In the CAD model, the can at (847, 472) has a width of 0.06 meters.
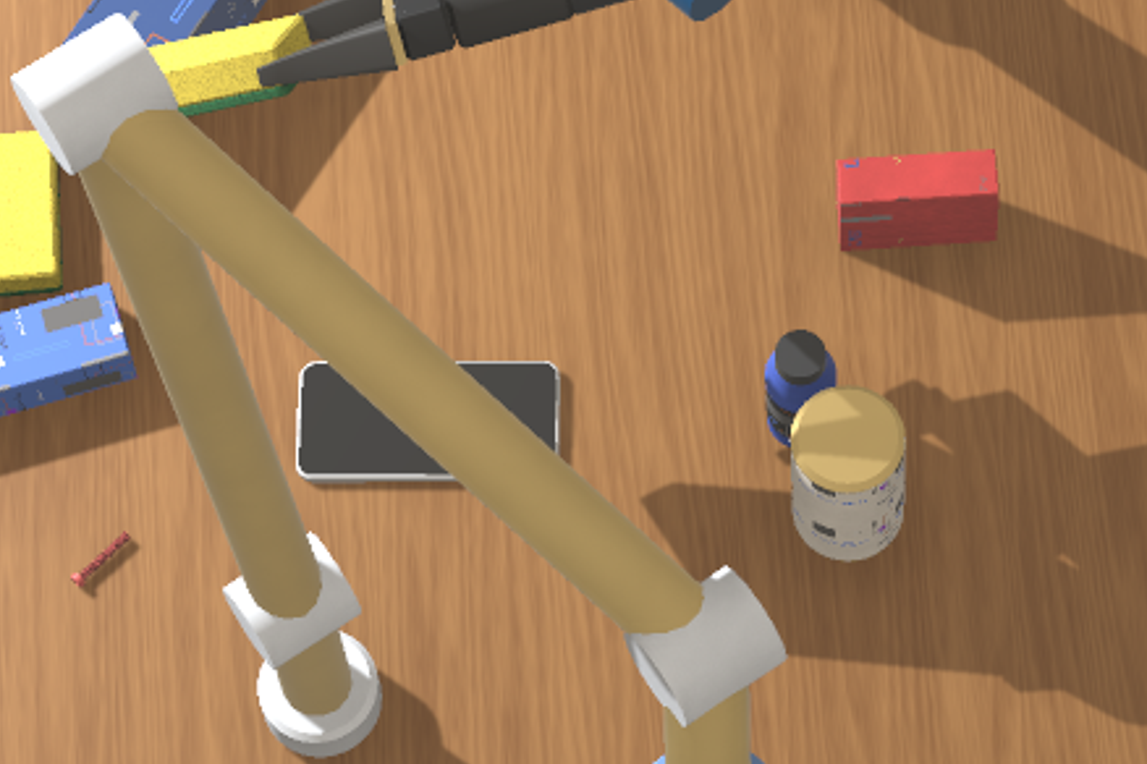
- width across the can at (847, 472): 0.06 meters
